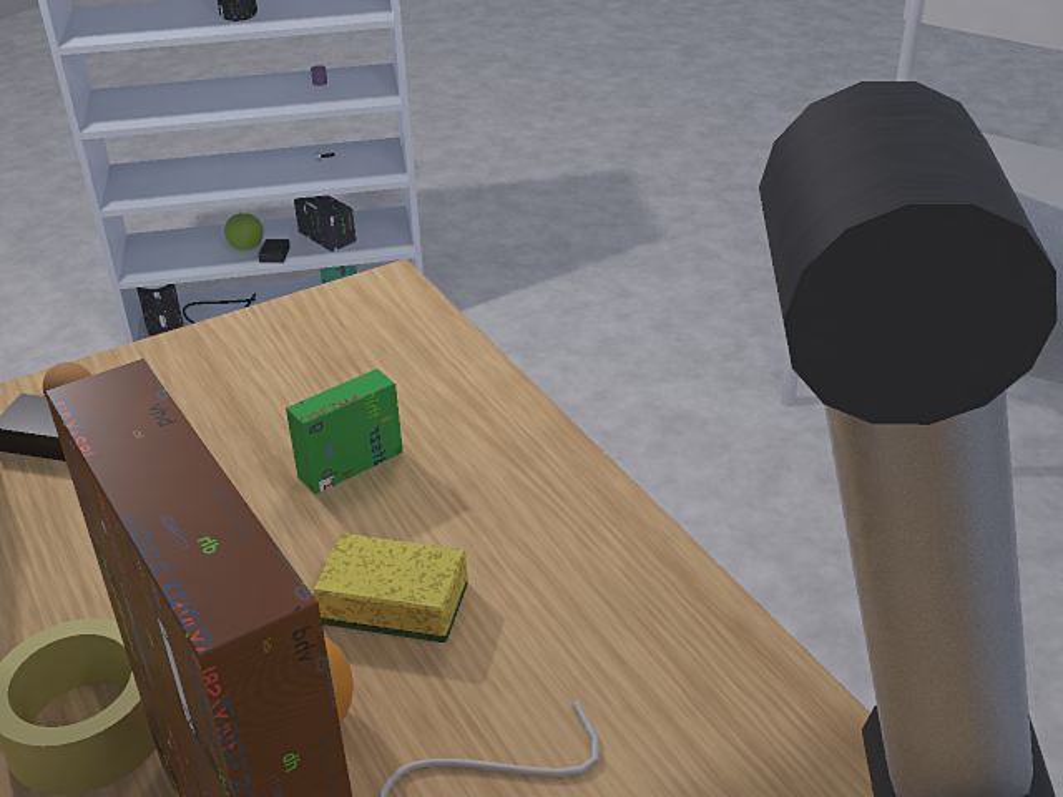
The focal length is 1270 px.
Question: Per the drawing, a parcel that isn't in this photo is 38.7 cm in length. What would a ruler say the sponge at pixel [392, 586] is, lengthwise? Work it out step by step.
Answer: Distance from the camera ≈ 89.4 cm
Edges: (320, 576), (463, 597)
Size in the image = √((463 - 320)² + (597 - 576)²) = 145 px
Physical size = distance from the camera · size in the image / focal length = 89.4 · 145 / 1270 = 10.2 cm
